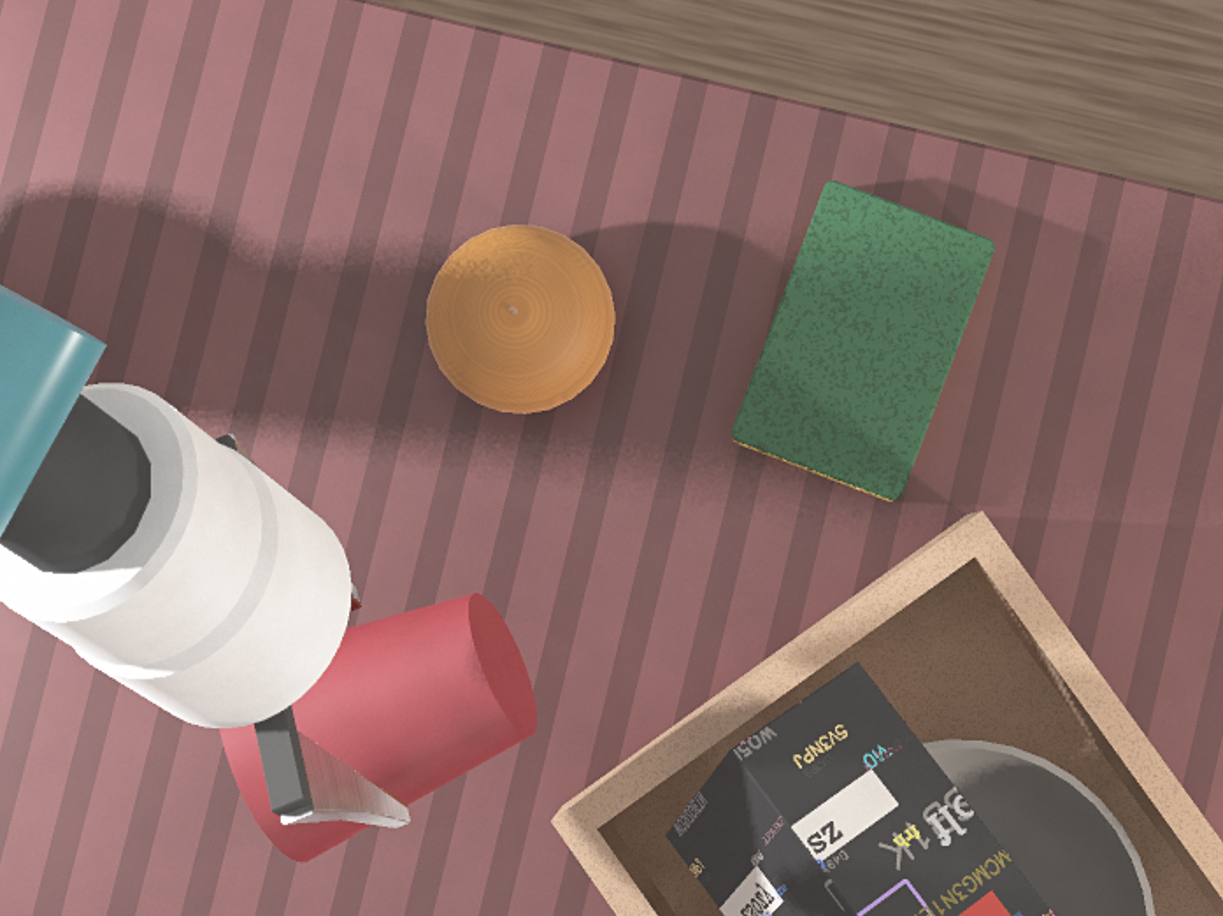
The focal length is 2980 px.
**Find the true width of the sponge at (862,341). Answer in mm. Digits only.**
71

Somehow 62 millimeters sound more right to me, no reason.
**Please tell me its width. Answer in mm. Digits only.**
71

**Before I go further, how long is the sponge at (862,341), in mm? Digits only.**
111

